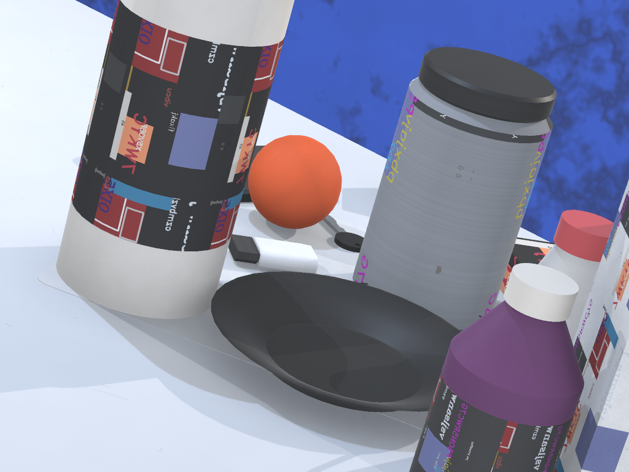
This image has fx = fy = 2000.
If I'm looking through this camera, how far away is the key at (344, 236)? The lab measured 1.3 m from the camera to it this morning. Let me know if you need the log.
1.3 m

